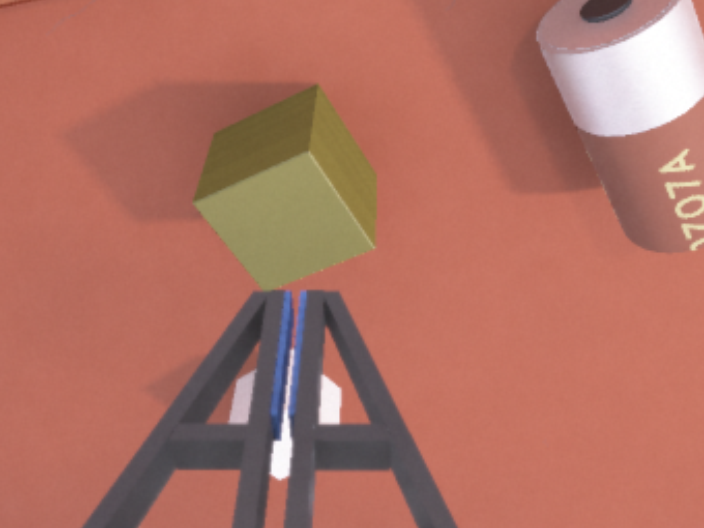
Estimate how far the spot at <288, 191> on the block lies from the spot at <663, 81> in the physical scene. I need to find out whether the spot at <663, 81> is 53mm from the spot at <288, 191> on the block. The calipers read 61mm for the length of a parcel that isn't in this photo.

~86mm

